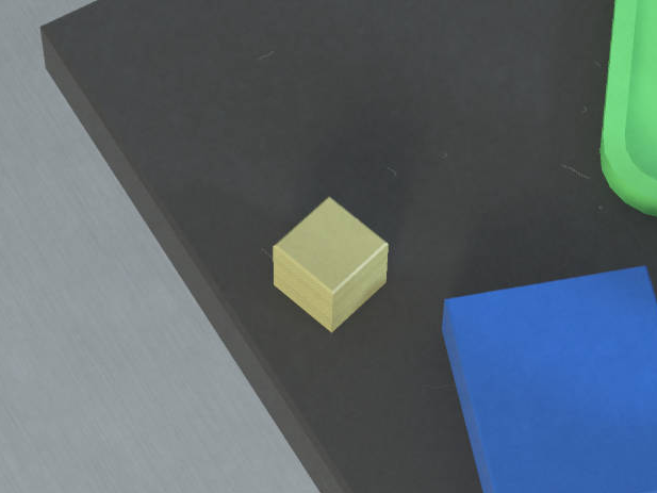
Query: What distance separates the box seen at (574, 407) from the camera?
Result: roughly 863 mm
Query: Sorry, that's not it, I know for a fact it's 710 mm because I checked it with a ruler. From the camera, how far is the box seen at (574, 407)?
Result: 710 mm
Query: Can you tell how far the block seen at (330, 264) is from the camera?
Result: roughly 727 mm
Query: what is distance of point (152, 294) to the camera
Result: roughly 1588 mm
